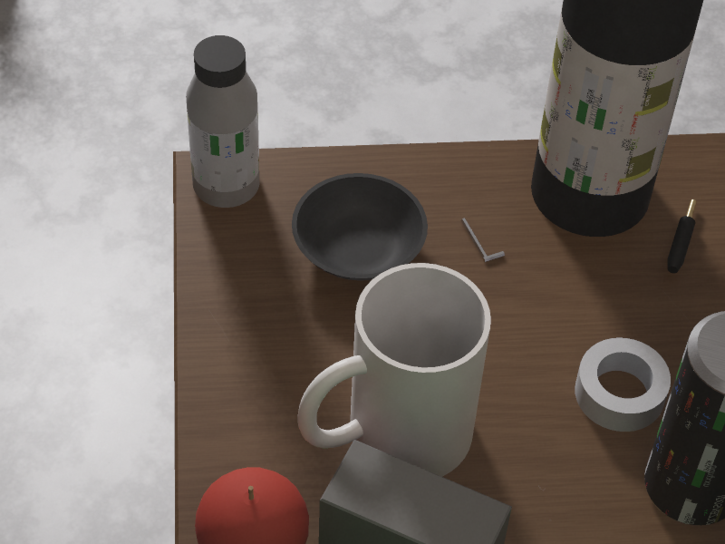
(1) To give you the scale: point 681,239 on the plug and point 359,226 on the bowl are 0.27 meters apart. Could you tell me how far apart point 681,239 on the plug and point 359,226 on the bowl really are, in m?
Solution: 0.27
